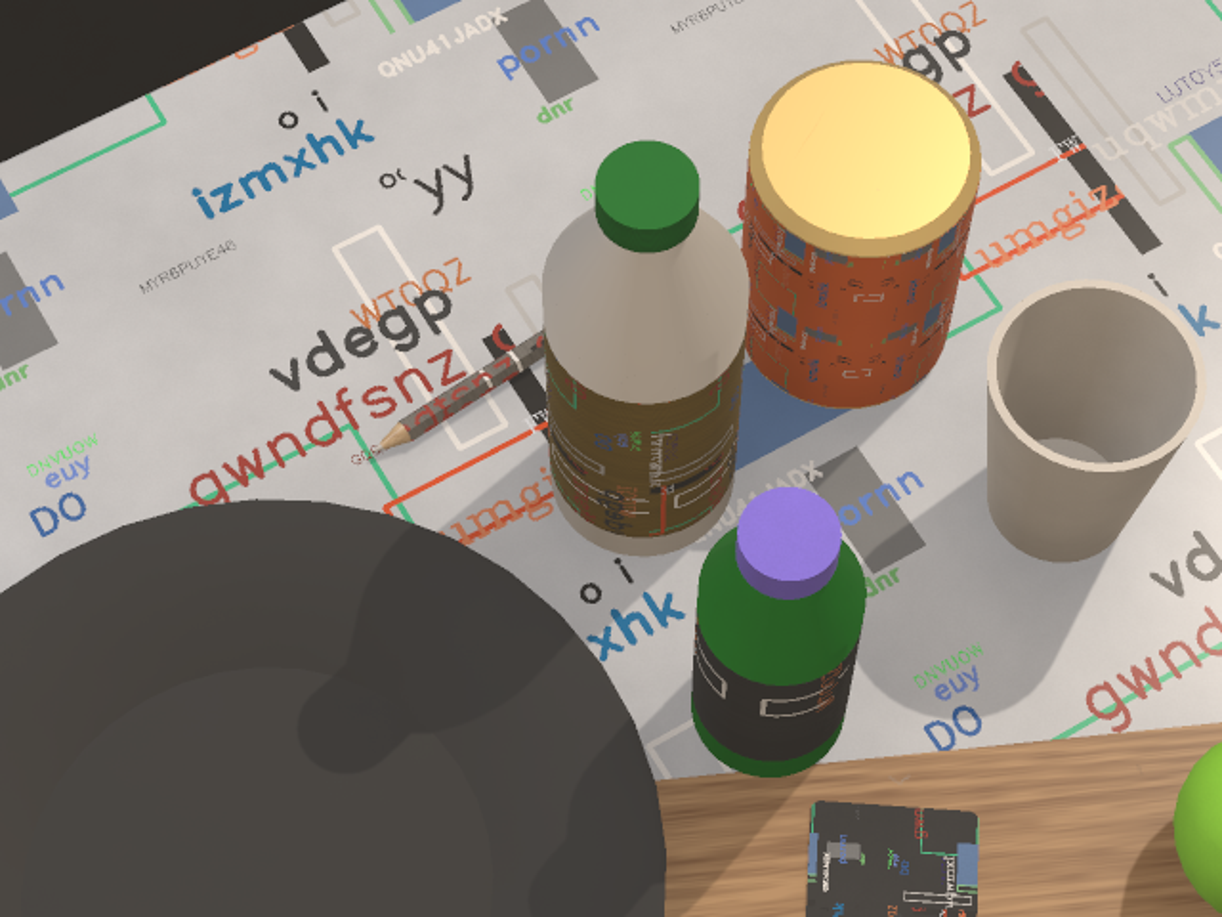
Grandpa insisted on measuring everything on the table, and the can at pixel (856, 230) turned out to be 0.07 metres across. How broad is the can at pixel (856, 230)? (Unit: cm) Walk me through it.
True span ≈ 7.0 cm (given)
Answer: 7.0 cm
